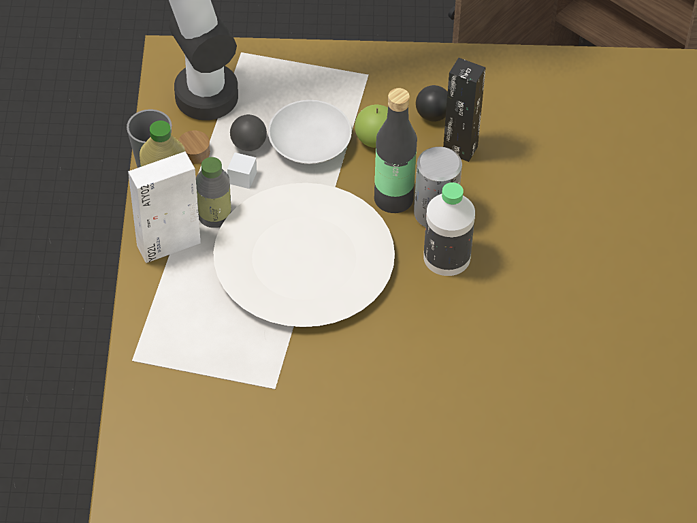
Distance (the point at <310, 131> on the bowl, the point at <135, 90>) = 1.33 meters.
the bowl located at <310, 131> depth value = 3.06 meters.
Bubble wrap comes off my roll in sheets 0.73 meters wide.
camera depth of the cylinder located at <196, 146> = 3.01 meters.
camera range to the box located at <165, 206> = 2.82 meters.
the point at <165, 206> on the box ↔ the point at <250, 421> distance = 0.34 meters.
